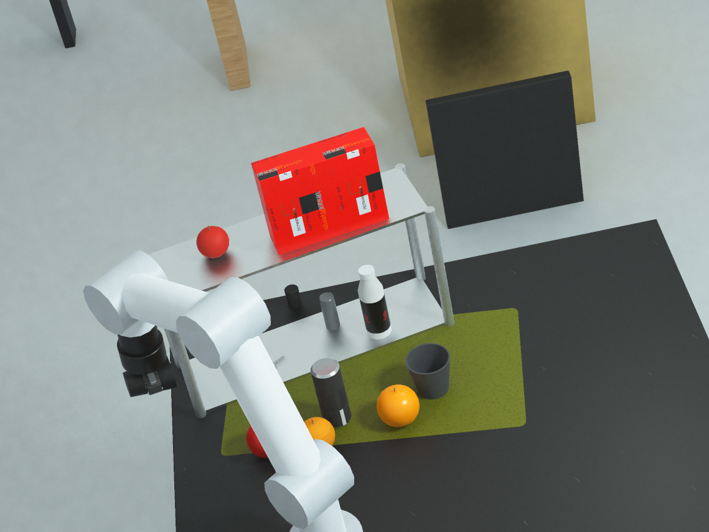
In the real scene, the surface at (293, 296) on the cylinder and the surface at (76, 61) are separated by 307 cm, point to point.
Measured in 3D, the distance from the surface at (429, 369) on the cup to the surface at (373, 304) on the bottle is 17 cm.
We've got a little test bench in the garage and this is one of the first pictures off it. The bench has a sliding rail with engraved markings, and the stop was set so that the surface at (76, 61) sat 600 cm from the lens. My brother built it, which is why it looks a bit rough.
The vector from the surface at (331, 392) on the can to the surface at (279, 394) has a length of 36 cm.
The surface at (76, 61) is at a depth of 600 cm.
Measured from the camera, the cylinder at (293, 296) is 320 cm away.
